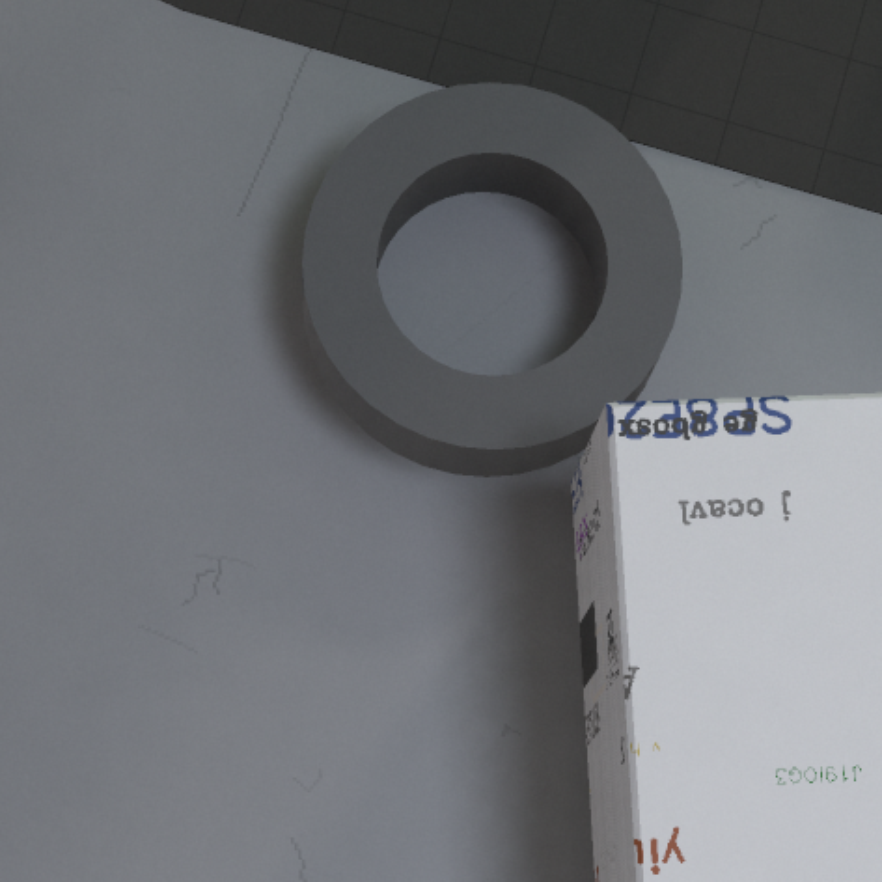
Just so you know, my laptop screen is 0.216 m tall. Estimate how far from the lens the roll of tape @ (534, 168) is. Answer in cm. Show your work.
Physical size ≈ 5.2 cm
Opposite edges: (303, 279), (681, 279)
Size in pixels = 681 - 303 = 378 px
Focal length ≈ 3010 px
Depth = focal length * physical size / size in pixels = 3010 * 5.2 / 378 = 41.4 cm
